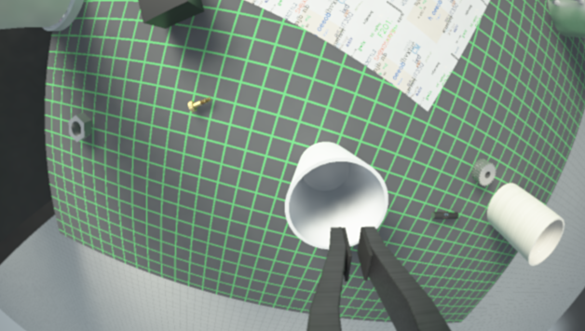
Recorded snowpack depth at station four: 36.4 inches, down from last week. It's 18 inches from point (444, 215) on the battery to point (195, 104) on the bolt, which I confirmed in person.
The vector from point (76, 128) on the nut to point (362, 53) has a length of 19.5 inches.
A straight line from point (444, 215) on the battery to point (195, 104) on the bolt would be 18 inches long.
